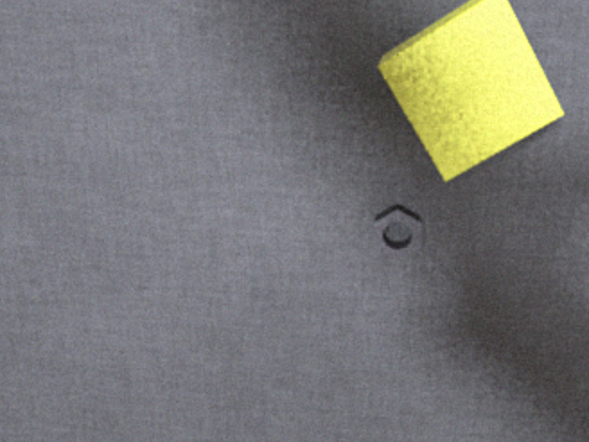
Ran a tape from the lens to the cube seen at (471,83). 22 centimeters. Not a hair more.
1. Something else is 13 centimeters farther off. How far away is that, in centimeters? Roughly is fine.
35 centimeters
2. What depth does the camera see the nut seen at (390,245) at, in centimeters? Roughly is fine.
Roughly 29 centimeters
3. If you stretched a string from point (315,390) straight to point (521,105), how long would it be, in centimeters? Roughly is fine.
Roughly 18 centimeters
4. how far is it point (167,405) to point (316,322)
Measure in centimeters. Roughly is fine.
Roughly 10 centimeters
